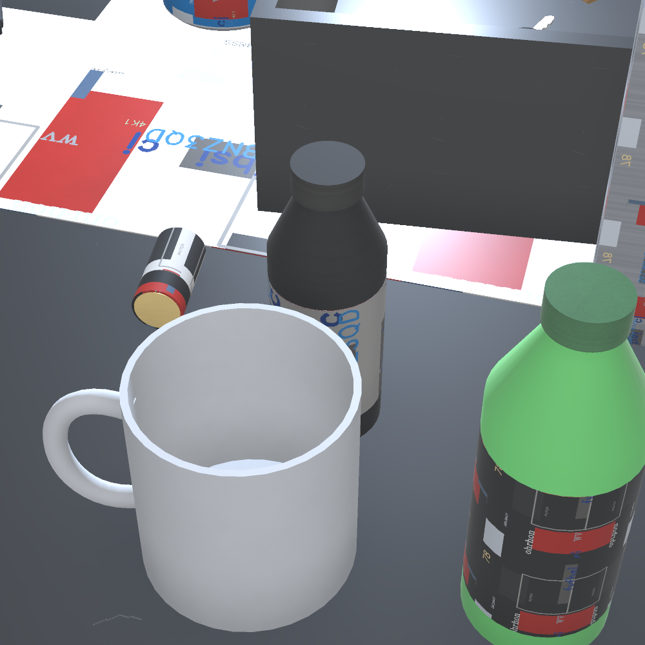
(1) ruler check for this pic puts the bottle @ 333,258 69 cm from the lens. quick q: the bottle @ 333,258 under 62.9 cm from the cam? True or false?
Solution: false
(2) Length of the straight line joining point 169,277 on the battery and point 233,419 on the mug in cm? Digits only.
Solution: 13.7
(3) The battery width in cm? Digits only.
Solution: 3.3
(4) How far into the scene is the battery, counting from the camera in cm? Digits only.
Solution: 84
